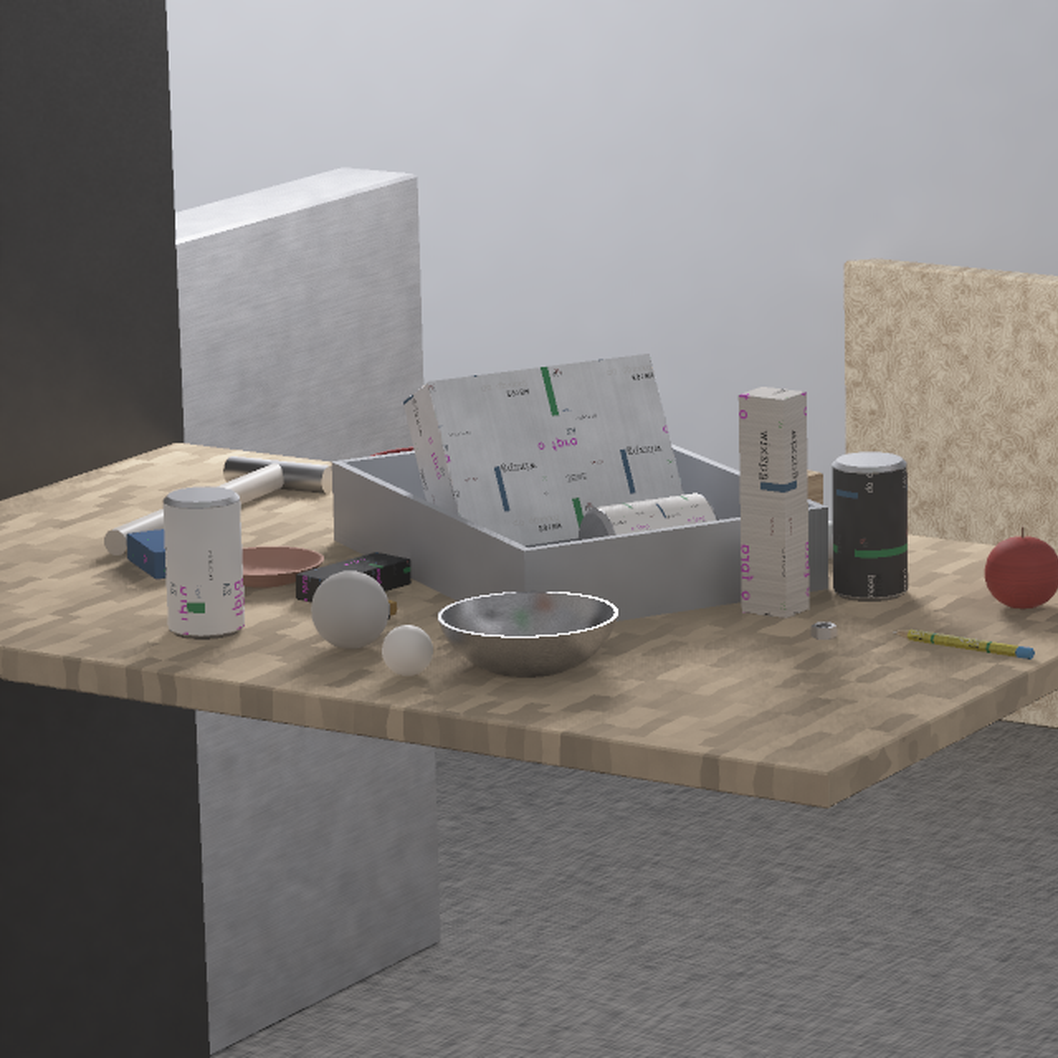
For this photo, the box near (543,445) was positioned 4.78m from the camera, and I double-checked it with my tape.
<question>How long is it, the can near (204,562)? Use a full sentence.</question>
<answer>The true length of the can near (204,562), not its pixel size, is 0.13m.</answer>
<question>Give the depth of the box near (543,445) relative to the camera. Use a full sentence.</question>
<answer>Measured from the camera, the box near (543,445) is 4.78m away.</answer>
